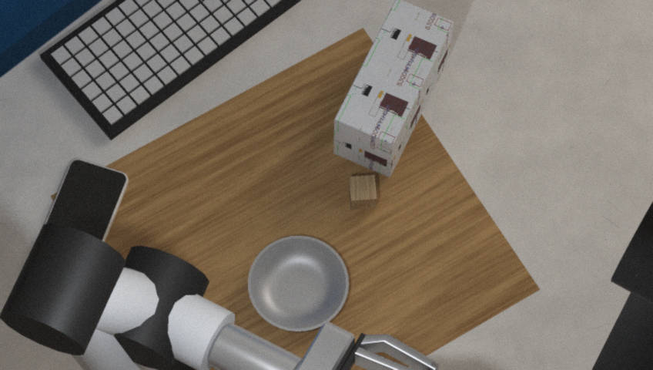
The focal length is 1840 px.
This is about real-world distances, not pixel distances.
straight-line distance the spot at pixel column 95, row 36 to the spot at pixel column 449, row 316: 51cm.
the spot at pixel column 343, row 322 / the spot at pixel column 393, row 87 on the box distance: 26cm.
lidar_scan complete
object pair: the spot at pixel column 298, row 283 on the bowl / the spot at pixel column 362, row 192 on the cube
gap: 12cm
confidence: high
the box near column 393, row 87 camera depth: 196cm.
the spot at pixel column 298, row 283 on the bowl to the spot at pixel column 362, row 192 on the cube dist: 12cm.
